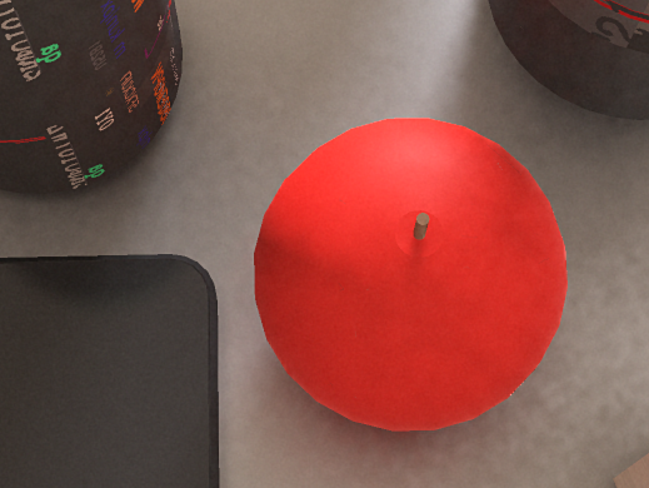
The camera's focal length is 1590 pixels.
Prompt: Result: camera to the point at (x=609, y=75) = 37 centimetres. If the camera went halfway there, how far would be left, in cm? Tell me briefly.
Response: That comes to 18.5 centimetres.

